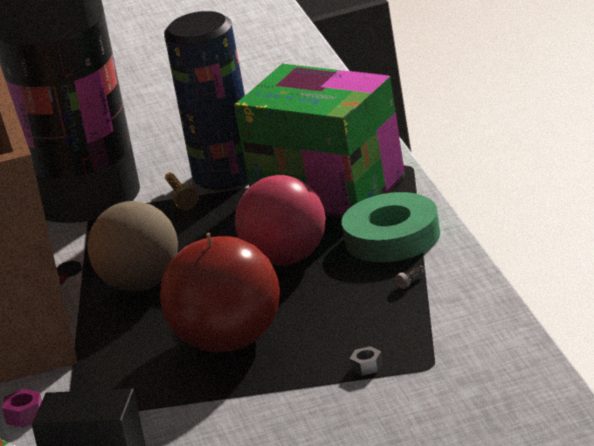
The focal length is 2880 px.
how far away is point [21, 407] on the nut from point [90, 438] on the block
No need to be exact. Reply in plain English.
Straight line: 0.1 m.

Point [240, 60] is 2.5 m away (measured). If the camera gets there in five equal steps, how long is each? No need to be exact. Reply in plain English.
That would be 0.5 m.

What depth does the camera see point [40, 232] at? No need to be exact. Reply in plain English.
2 m from the camera.

